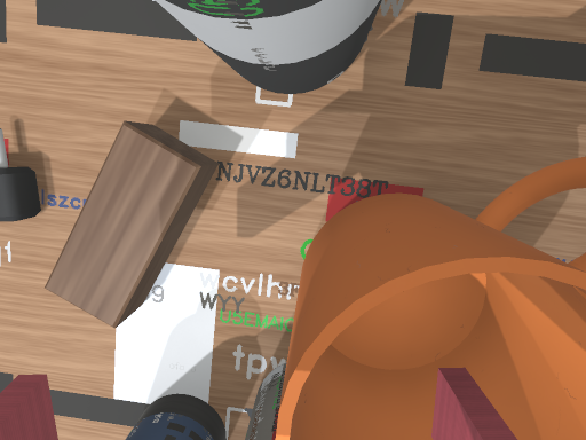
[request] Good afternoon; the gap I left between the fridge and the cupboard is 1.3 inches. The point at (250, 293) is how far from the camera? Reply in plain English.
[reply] Maybe 7.6 inches.
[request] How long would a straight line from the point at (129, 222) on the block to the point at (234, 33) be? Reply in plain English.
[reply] The distance is about 4 inches.
